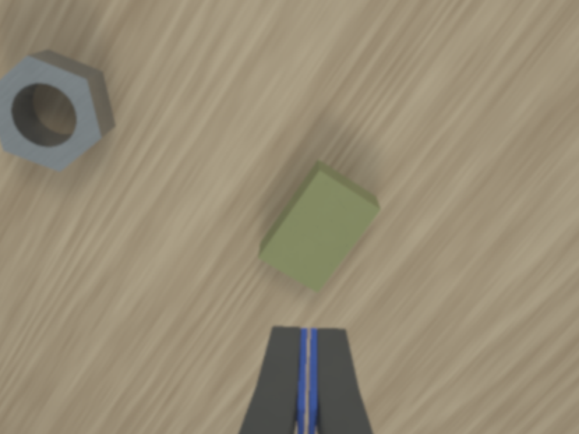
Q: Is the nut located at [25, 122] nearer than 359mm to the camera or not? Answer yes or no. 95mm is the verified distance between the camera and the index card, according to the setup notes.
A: yes
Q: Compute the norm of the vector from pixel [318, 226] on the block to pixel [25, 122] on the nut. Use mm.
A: about 123mm
